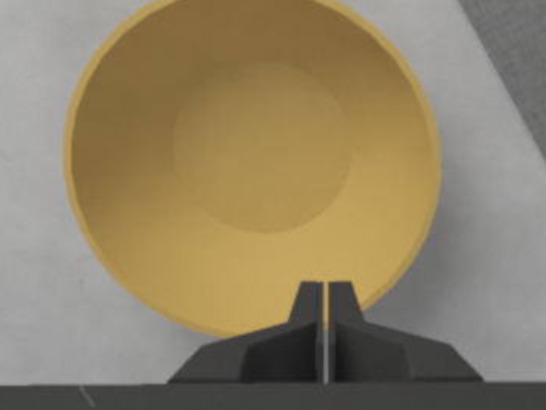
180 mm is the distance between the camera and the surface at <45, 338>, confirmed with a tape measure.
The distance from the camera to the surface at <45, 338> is 180 mm.
